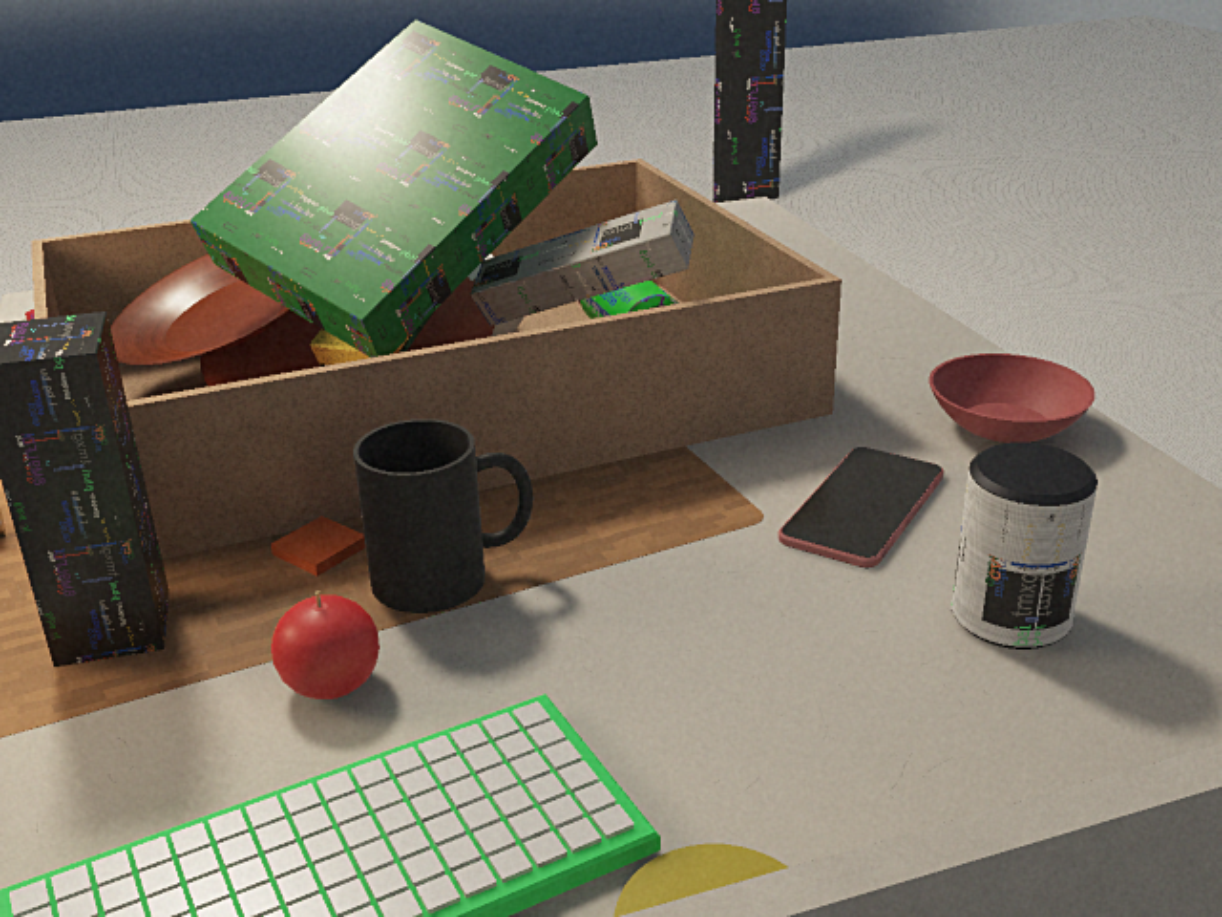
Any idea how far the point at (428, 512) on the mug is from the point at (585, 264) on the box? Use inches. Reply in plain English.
The 3D distance between the point at (428, 512) on the mug and the point at (585, 264) on the box comes to 11.8 inches.
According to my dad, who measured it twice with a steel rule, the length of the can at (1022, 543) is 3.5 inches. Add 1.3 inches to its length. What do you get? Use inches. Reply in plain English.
It works out to 4.8 inches.
